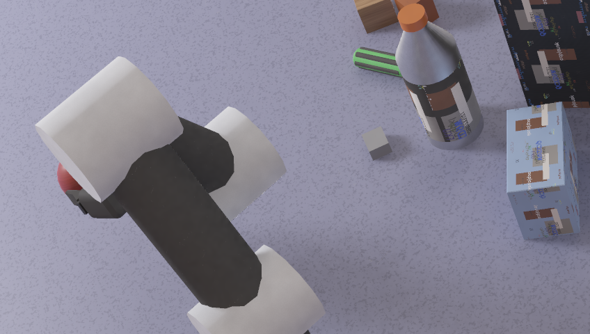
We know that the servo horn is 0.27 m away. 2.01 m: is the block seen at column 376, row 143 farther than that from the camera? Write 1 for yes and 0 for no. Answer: 0
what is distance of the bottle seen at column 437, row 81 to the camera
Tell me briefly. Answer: Roughly 1.51 m from the viewpoint.
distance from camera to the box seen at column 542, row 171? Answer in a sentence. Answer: It's 1.43 m away.
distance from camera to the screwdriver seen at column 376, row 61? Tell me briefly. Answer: Somewhere near 1.7 m.
